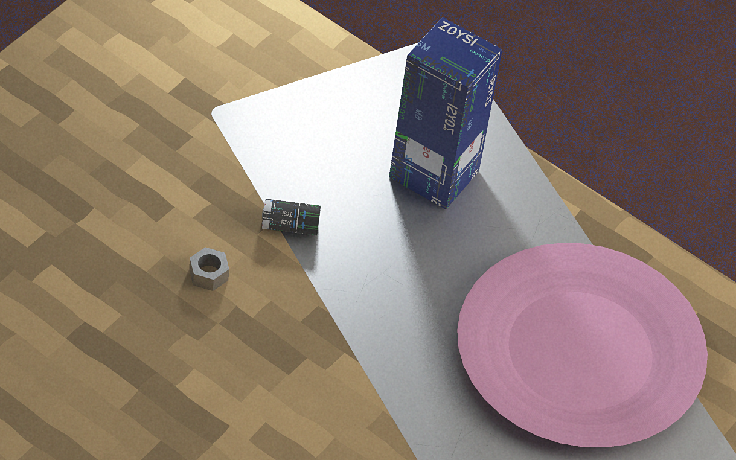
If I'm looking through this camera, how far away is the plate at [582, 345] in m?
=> Approximately 2.72 meters.
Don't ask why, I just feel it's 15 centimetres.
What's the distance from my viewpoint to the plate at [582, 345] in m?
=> Approximately 2.72 meters.
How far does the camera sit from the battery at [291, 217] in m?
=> Approximately 2.76 meters.
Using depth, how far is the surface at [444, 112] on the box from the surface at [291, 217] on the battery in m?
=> Approximately 0.2 meters.
